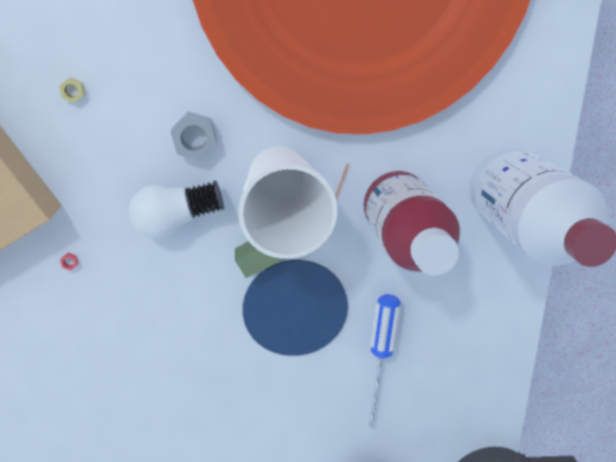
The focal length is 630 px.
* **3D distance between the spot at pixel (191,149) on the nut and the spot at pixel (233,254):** 10 cm
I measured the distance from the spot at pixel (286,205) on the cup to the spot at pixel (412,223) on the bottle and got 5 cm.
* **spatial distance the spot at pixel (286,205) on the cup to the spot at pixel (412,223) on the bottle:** 5 cm
